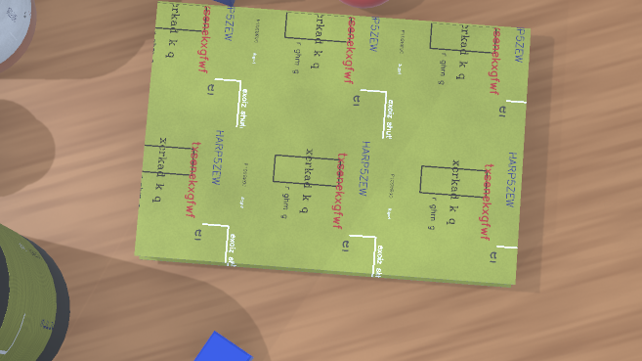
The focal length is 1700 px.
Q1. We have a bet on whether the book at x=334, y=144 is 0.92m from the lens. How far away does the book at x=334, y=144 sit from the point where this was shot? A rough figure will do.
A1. I'd estimate 0.78m.

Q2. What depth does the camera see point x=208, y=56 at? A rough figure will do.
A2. Roughly 0.79m.

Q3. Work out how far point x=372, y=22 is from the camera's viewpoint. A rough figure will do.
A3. The camera is 0.79m from point x=372, y=22.

